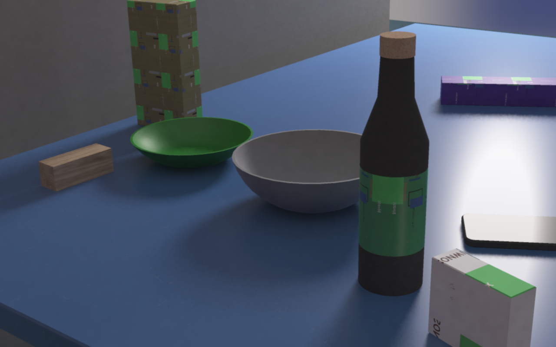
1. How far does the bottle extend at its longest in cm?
approx. 23.5 cm
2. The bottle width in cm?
approx. 5.8 cm
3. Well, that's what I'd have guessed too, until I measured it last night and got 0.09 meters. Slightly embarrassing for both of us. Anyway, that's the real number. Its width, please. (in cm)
9 cm
